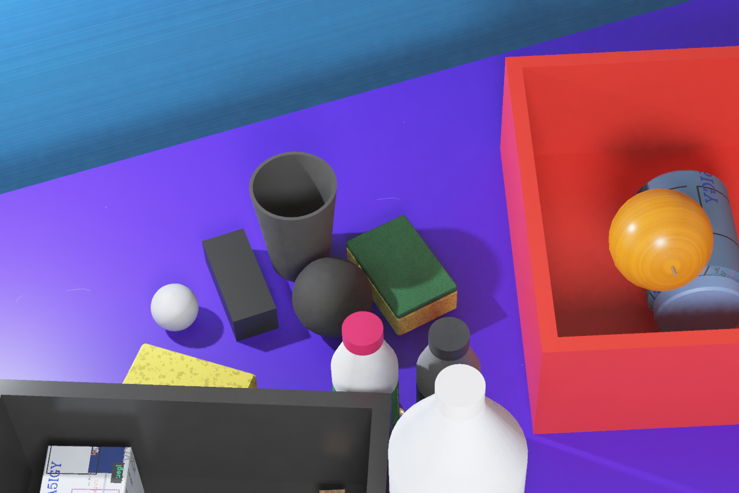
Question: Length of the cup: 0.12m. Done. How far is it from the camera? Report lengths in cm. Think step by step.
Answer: True size: about 12.0 cm, as given
Edges: (282, 153), (316, 259)
Apparent size = sqrt((316 - 282)^2 + (259 - 153)^2) = 111 px
Focal length: about 1600 px
Depth = focal length * true size / apparent size = 1600 * 12.0 / 111 = 173.0 cm
